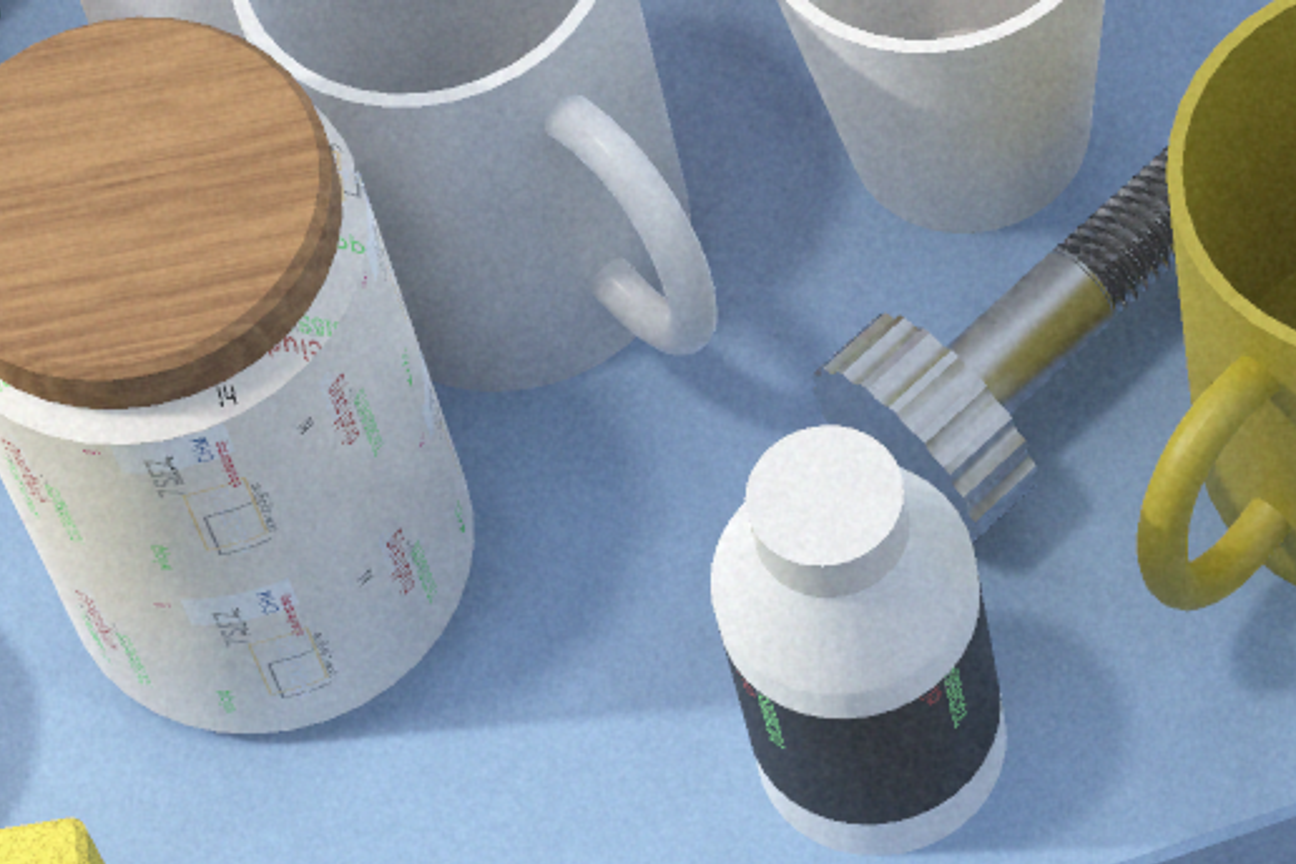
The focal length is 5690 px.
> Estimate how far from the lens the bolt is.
45.9 in
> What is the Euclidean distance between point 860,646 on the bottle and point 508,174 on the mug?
5.1 in
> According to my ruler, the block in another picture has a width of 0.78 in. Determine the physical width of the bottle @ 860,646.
2 in
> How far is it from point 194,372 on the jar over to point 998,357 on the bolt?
7.4 in
